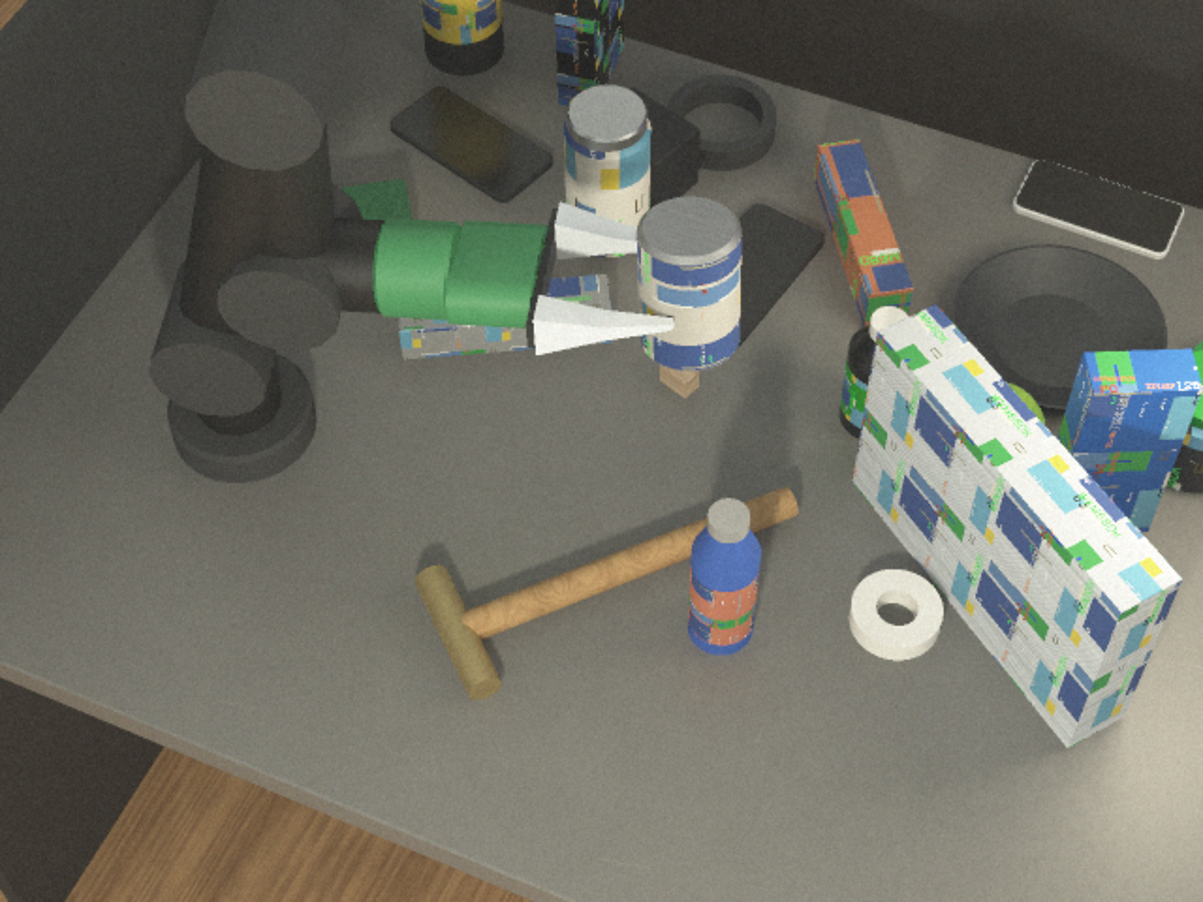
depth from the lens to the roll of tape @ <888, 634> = 1.5 meters
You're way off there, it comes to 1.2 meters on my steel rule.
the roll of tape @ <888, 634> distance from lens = 1.2 meters
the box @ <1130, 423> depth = 1.2 meters
